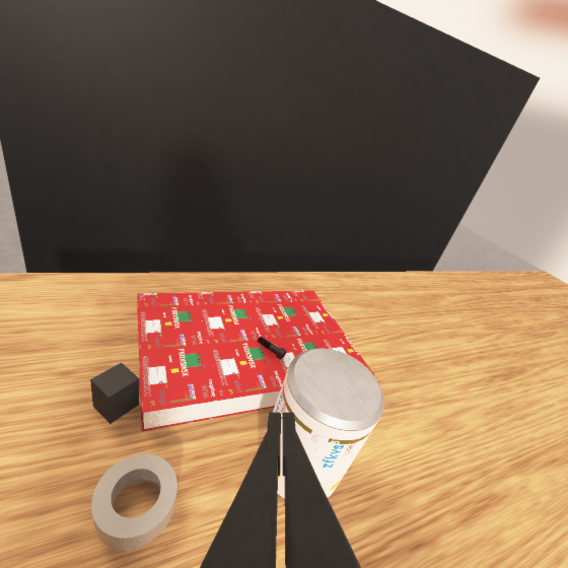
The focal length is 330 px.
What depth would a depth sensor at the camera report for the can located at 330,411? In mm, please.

215 mm.

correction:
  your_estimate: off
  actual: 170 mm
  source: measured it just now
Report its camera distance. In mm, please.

170 mm.

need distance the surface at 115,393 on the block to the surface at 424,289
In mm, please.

459 mm.

